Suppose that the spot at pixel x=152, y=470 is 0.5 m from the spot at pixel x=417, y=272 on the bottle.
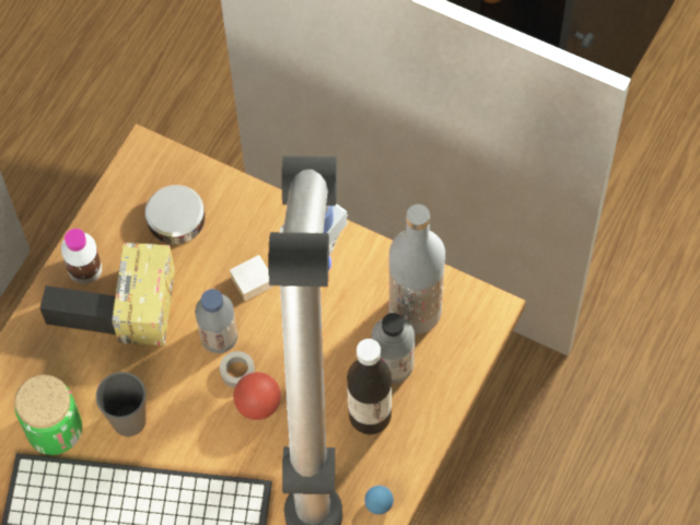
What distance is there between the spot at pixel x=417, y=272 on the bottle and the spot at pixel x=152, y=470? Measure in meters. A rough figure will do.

0.5 m

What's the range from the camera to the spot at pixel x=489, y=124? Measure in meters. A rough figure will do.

~3.3 m

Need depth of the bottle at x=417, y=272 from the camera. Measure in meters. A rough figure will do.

~2.8 m

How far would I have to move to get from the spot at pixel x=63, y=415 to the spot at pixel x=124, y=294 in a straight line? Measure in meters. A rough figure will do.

~0.2 m

